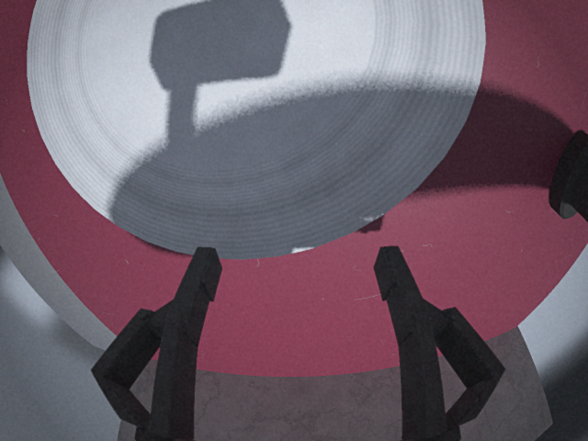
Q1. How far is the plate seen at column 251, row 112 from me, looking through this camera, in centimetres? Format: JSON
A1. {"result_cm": 9.4}

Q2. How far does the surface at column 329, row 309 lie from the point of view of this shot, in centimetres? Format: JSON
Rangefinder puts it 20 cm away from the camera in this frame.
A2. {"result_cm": 20}

